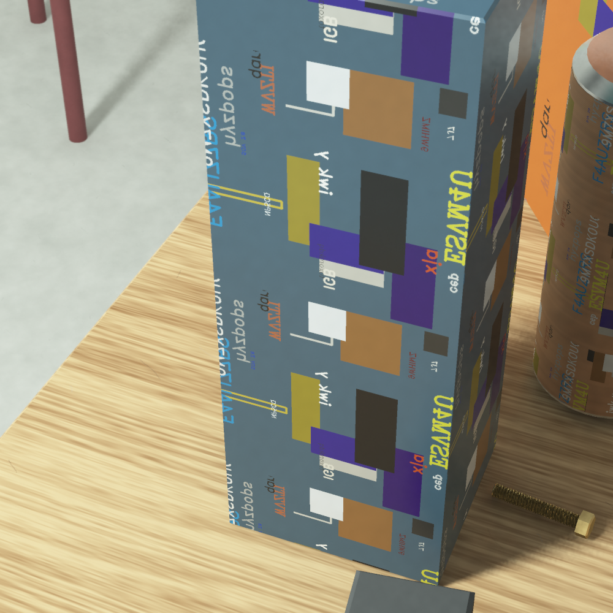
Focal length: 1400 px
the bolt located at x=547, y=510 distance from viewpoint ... 46 cm
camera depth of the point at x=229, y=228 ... 38 cm
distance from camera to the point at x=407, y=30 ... 32 cm
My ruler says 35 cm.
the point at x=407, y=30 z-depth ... 35 cm
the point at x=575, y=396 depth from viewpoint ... 54 cm
